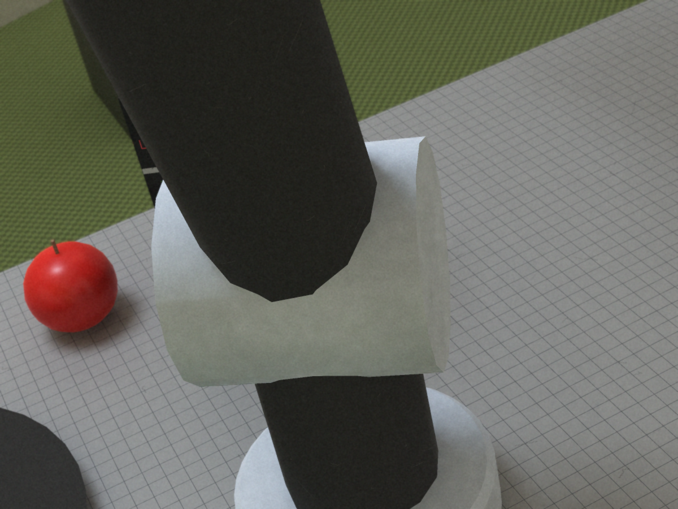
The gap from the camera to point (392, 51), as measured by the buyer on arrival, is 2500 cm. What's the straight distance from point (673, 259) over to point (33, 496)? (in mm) Close to 408 millimetres.
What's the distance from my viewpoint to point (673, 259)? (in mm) Maybe 770 millimetres.
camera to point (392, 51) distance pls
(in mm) About 2539 millimetres, going by the photo. Is 2500 cm a typo?
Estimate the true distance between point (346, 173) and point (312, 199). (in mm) Roughly 18 millimetres in a straight line.
